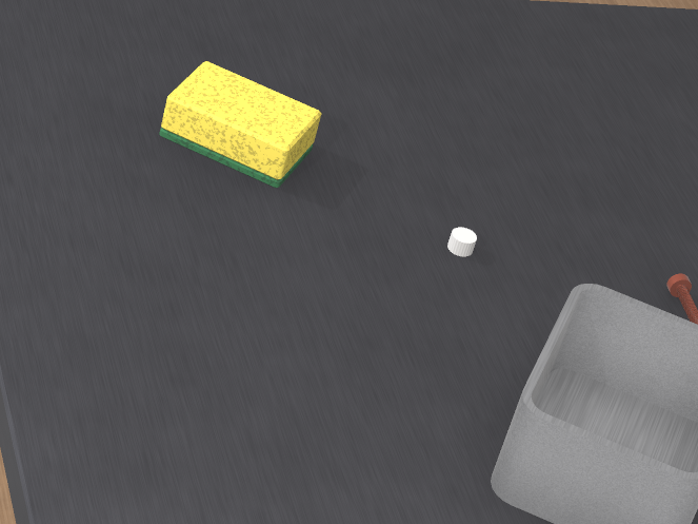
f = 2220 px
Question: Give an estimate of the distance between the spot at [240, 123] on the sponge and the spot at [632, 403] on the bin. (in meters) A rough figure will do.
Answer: about 0.3 m

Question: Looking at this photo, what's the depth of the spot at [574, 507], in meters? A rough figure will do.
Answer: about 1.3 m

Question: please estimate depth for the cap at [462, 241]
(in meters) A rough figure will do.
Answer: about 1.5 m

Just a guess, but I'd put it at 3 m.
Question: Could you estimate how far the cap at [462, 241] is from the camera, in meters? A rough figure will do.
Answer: about 1.5 m

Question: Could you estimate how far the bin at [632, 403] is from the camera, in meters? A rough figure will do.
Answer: about 1.4 m

